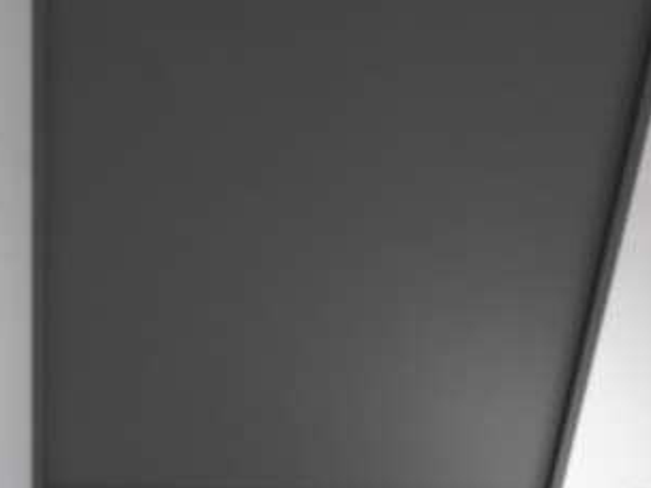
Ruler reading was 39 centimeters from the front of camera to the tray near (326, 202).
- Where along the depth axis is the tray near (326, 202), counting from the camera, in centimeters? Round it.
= 39
